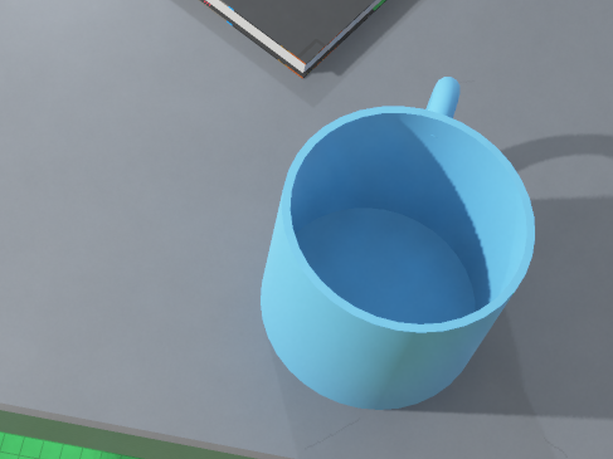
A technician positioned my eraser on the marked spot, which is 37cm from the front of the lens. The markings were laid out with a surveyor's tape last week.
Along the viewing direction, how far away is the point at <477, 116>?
about 53.2cm

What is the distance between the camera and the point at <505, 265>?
about 44.2cm

